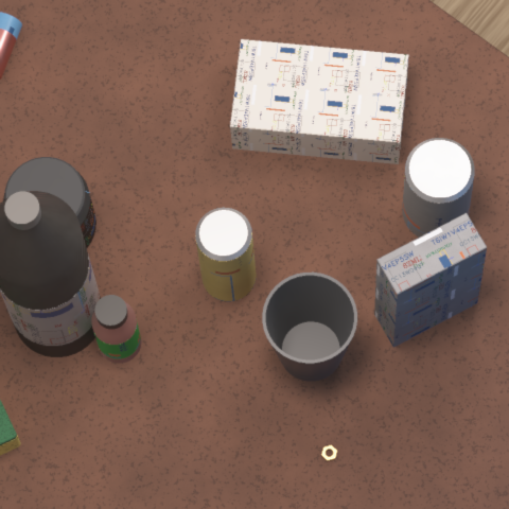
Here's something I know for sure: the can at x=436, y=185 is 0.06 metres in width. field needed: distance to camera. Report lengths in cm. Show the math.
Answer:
Physical size = 6.0 cm (given)
Endpoints: (404, 185), (471, 190)
Apparent size = √((471 - 404)² + (190 - 185)²) = 67 px
Focal length ≈ 2620 px
Distance = focal length × physical size / apparent size = 2620 × 6.0 / 67 = 234.6 cm
